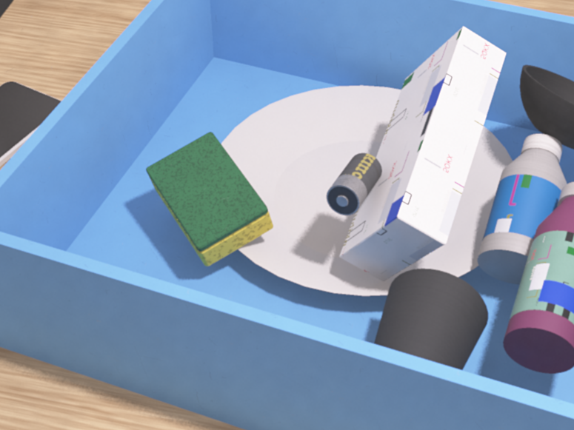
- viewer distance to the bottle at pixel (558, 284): 0.704 m
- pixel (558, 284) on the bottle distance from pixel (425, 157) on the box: 0.129 m
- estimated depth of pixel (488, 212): 0.866 m
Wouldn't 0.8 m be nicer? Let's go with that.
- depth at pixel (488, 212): 0.866 m
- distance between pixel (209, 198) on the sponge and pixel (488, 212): 0.227 m
